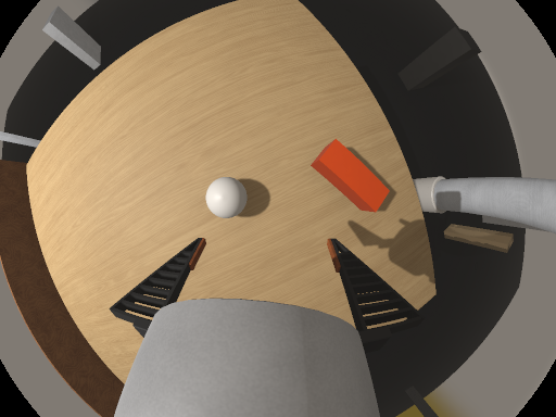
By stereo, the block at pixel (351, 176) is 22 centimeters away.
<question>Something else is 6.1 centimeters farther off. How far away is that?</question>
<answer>28.1 centimeters.</answer>
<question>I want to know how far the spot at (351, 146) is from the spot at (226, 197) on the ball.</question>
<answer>18.7 centimeters.</answer>
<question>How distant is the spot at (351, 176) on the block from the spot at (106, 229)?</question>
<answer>37.6 centimeters.</answer>
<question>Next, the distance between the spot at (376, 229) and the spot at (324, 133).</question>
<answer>16.2 centimeters.</answer>
